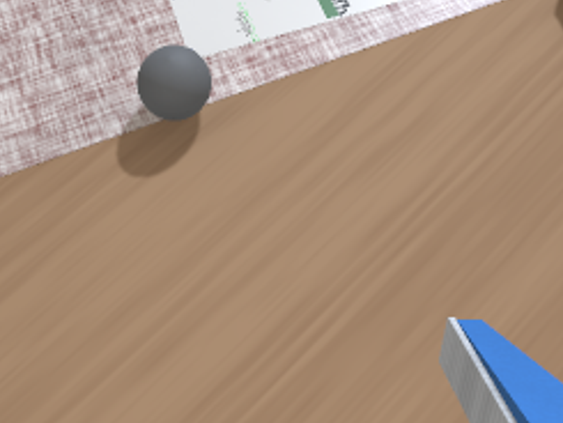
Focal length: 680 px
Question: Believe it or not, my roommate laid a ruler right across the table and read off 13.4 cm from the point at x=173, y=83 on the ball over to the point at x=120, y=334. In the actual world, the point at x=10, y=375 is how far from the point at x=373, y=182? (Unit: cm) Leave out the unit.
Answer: 21.1

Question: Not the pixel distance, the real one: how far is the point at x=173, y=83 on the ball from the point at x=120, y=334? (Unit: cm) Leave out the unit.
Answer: 13.4

